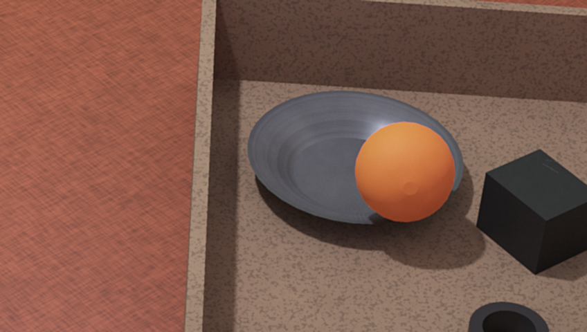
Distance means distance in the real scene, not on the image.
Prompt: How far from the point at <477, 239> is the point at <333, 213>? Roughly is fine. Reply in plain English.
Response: 0.1 m

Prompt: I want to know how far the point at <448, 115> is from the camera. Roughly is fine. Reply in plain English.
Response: Around 1.4 m.

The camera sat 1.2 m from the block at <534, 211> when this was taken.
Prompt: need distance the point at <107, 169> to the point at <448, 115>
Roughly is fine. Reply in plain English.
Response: It comes to 0.2 m.

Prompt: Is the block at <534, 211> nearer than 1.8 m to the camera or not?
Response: yes

